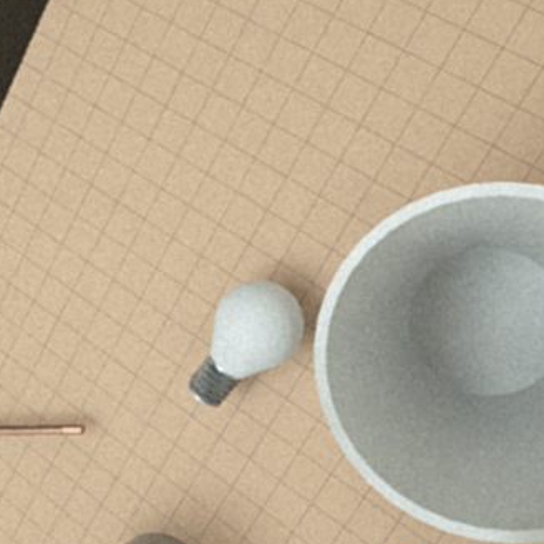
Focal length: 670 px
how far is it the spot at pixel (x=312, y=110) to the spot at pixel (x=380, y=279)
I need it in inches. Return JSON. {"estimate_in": 3.8}
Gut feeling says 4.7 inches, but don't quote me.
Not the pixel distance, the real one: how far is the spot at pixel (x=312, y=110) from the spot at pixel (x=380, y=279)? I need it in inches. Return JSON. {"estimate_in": 3.8}
